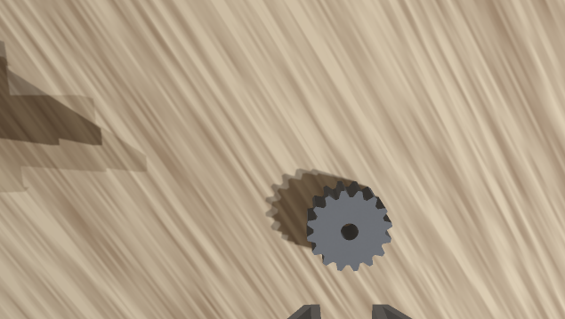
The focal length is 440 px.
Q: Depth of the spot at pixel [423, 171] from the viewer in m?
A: Approx. 0.184 metres.
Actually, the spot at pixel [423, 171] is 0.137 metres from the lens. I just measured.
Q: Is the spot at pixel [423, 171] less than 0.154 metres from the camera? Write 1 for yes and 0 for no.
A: 1
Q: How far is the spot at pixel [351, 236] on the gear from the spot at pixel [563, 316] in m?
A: Approx. 0.083 metres.
